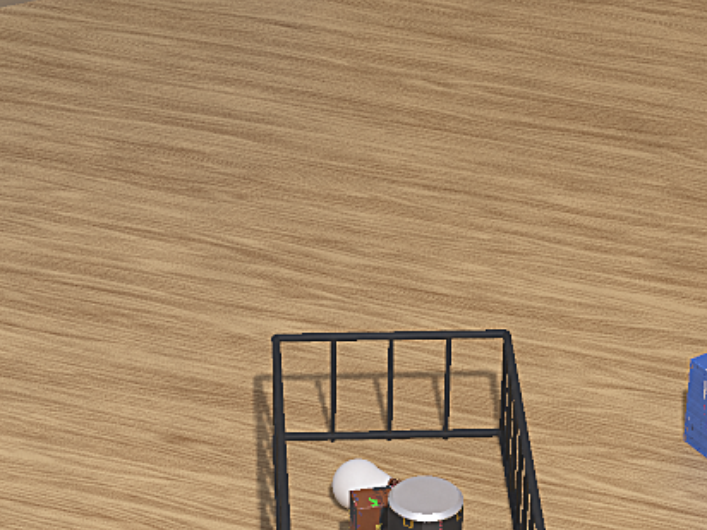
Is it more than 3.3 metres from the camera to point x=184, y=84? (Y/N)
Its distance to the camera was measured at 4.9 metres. Y
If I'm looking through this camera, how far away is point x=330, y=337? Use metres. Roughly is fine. 3.9 metres
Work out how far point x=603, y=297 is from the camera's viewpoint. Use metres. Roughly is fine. 4.3 metres
